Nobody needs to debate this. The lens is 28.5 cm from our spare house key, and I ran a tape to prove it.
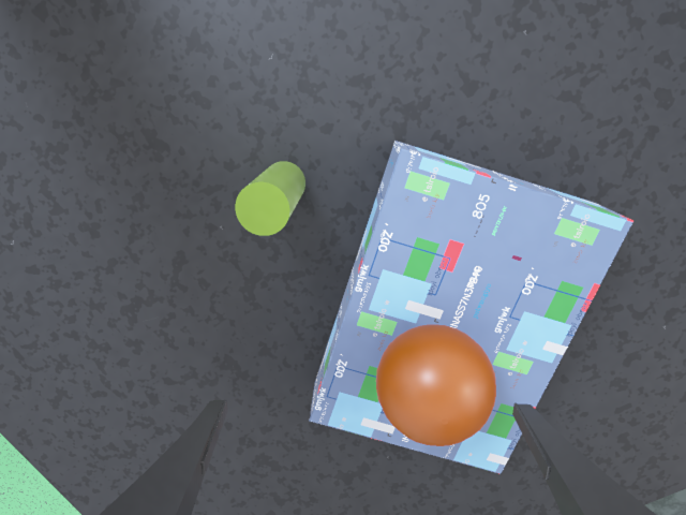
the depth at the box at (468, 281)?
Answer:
About 28.8 cm from the camera.
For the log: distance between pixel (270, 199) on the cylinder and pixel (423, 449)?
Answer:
roughly 20.4 cm
